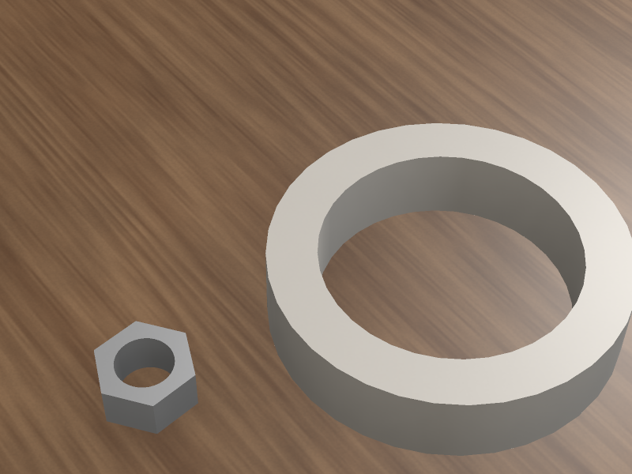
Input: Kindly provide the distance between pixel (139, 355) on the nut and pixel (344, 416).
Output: roughly 0.06 m
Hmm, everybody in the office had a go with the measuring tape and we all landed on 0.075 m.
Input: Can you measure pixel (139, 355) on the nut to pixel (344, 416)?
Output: 0.075 m
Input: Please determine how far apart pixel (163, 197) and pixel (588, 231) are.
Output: roughly 0.166 m
